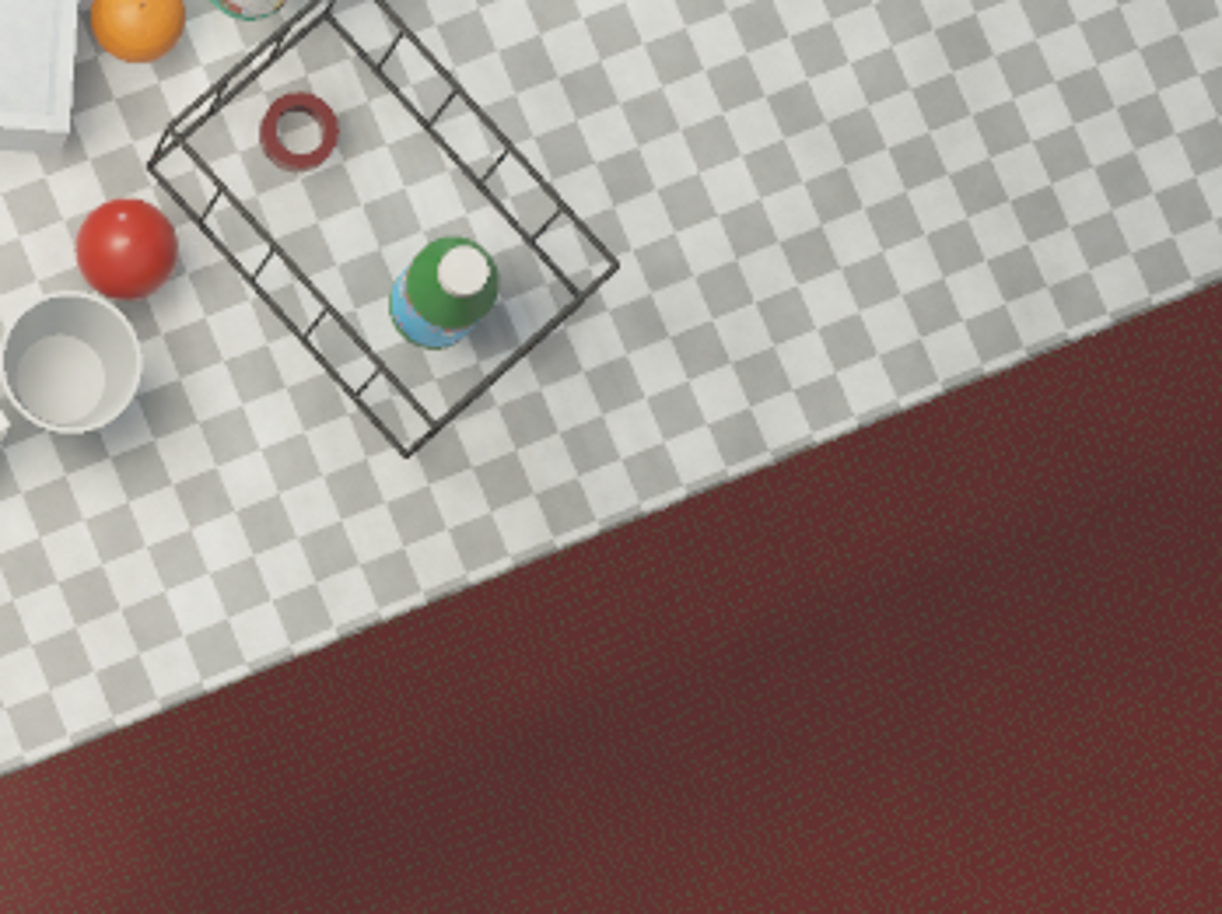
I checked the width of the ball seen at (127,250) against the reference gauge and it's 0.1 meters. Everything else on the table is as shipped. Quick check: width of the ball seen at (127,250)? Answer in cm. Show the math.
Real size ≈ 10.0 cm (given)
No estimate is needed, so the answer is 10.0 cm.
